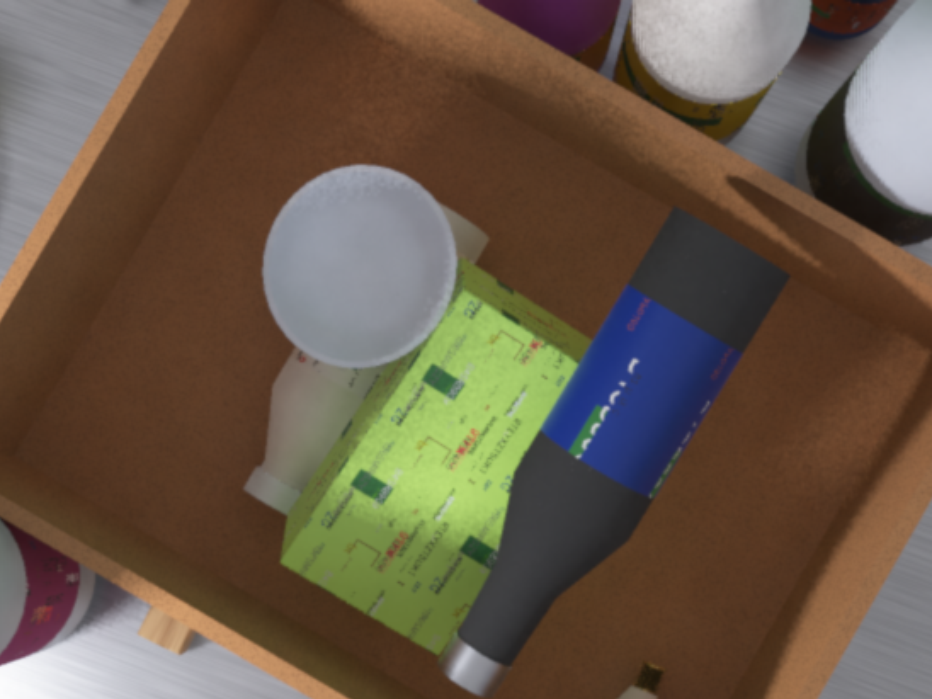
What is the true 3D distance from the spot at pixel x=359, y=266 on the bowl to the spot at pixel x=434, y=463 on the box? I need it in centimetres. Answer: Approx. 10.1cm.
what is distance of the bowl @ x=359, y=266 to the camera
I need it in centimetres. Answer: Approx. 96.2cm.
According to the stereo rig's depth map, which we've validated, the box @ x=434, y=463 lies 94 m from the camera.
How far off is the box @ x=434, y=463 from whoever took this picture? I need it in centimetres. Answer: About 94.3cm, going by the photo. Is 94 m a typo?
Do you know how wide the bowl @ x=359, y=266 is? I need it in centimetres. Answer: Approx. 9.2cm.
